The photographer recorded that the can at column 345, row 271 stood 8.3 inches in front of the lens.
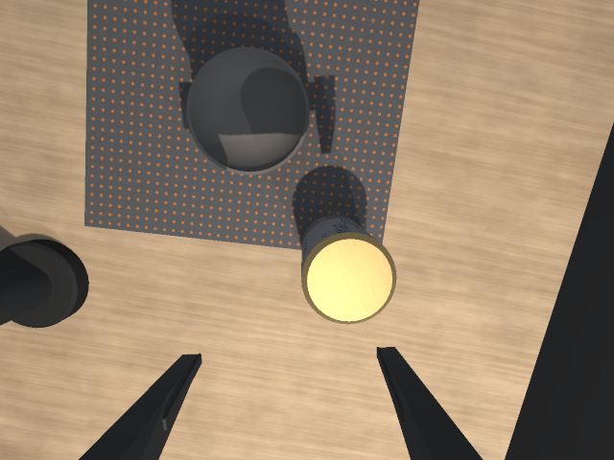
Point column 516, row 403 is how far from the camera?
14.1 inches.

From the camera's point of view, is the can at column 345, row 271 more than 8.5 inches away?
Nope.

